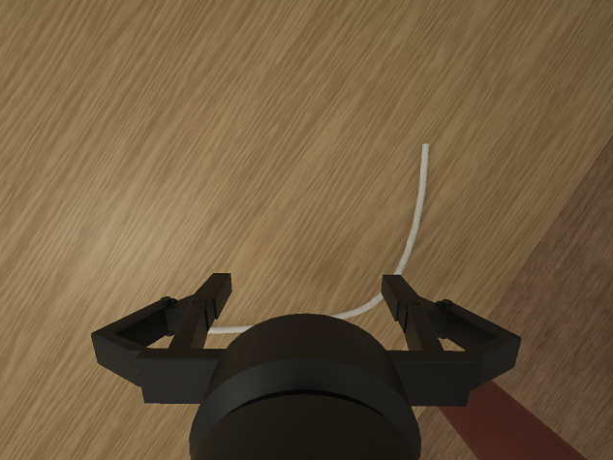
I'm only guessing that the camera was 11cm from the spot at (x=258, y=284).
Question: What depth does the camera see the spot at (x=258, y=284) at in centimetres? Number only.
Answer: 23.7

